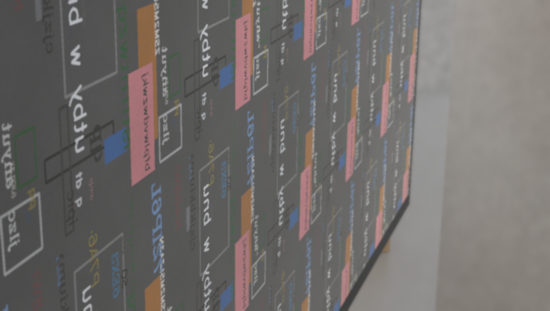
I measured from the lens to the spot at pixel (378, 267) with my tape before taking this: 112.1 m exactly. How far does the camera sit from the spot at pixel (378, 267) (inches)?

That 112.1 m doesn't fit this picture. I'd estimate 112.1 in.

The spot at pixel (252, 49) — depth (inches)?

14.1 in

